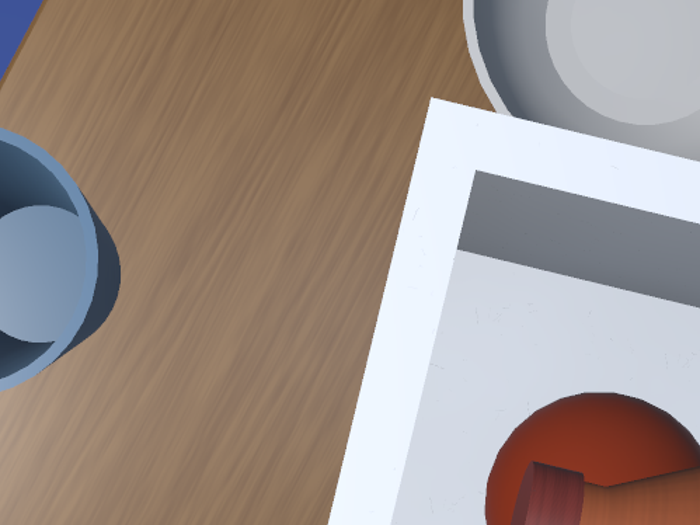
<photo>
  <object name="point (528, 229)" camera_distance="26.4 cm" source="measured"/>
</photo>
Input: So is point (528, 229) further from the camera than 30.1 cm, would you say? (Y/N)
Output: N
